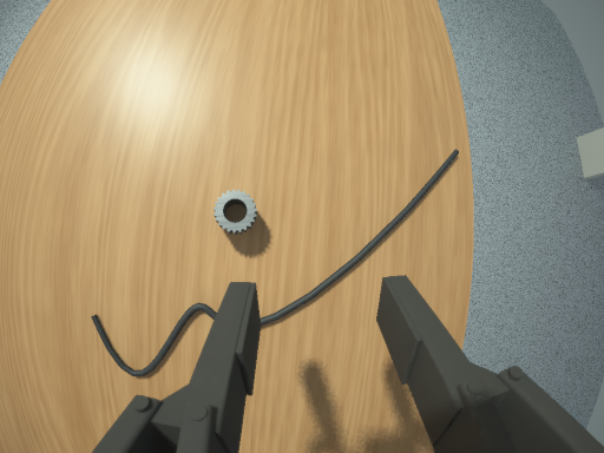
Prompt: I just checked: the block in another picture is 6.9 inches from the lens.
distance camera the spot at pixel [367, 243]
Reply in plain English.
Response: Roughly 8.4 inches.

